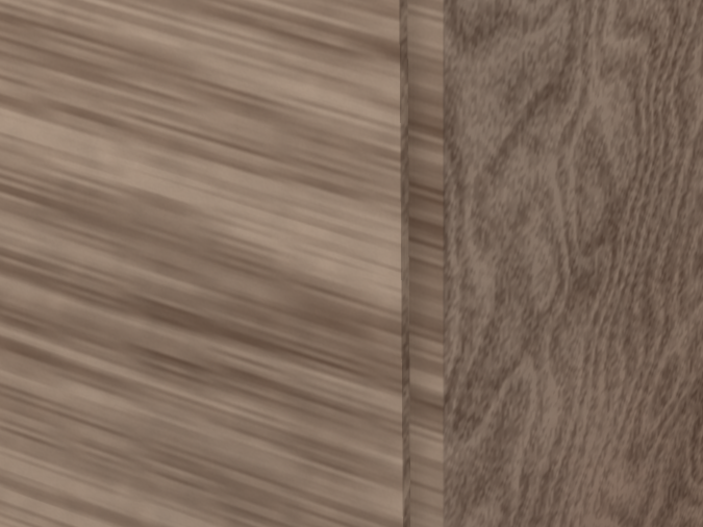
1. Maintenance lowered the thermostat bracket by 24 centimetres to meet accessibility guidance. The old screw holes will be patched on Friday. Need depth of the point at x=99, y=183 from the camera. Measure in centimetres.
Around 85 centimetres
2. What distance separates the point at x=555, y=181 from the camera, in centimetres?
Around 85 centimetres
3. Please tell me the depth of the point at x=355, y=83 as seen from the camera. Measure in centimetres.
Around 80 centimetres
